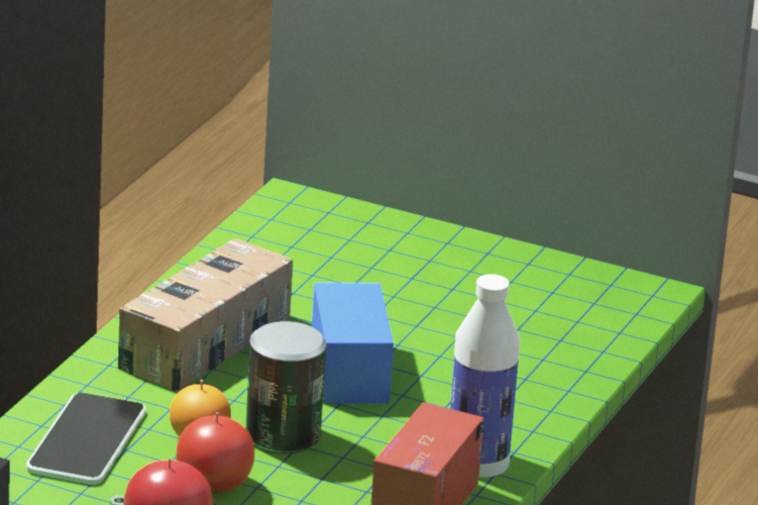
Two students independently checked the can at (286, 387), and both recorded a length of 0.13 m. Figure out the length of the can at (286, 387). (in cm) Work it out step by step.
Actual size = 13.0 cm (your figure)
Answer: 13.0 cm
